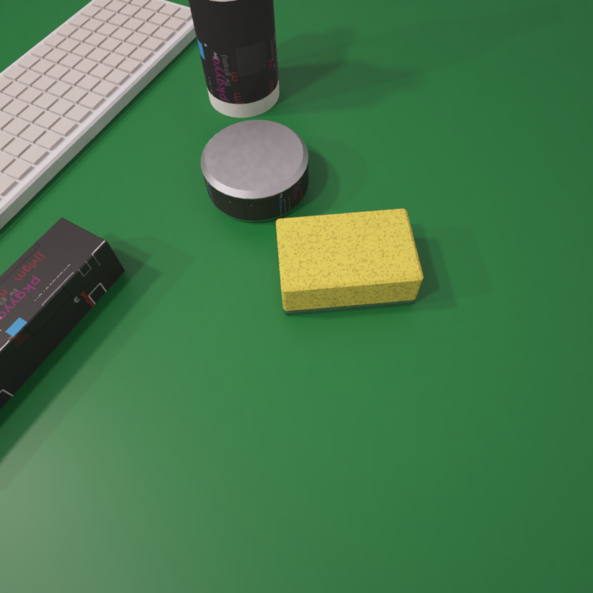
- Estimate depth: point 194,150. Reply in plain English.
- It's 42.9cm away.
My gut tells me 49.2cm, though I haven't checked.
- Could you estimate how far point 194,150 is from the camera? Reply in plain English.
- About 42.9cm.
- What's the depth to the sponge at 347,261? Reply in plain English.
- About 32.2cm.
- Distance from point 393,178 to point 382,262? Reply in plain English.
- ~11.8cm
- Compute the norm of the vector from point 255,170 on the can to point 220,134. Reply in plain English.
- Around 5cm, point to point.
